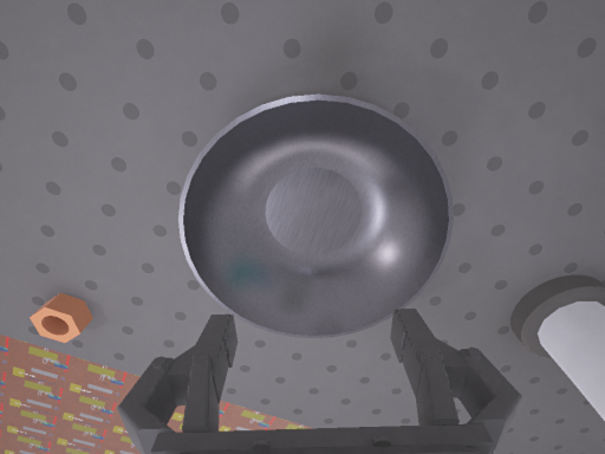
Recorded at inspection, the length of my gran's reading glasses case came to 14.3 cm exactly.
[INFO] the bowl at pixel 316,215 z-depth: 25.3 cm
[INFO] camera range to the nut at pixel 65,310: 28.3 cm
